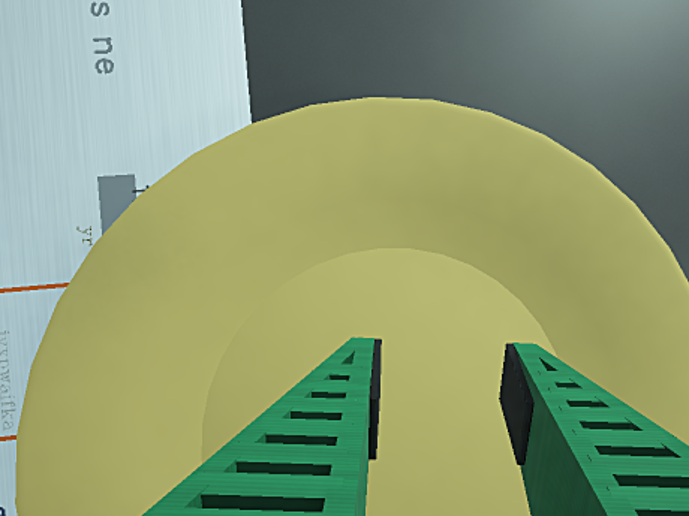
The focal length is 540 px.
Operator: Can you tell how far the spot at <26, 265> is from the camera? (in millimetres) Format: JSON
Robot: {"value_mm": 215}
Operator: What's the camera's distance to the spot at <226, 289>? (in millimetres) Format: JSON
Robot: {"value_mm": 210}
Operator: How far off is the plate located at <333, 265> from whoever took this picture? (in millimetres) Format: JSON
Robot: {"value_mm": 216}
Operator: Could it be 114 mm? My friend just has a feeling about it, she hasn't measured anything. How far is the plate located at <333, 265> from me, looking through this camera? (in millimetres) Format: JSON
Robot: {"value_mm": 216}
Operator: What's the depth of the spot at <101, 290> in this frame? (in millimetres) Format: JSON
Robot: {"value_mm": 194}
